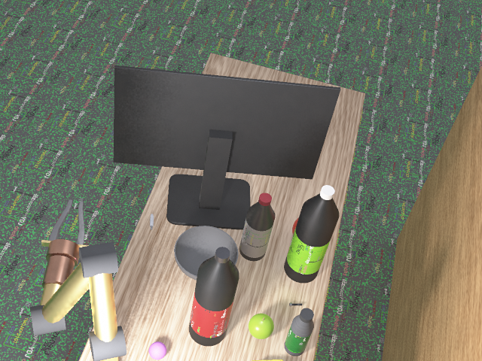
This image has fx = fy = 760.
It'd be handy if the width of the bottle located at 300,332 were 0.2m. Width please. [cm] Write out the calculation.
Distance from the camera: about 168.2 cm
Edge pixels: (290, 328), (310, 335)
Size in the image = sqrt((310 - 290)^2 + (335 - 328)^2) = 21 px
True size = distance from the camera * size in the image / focal length = 168.2 * 21 / 760 = 4.6 cm
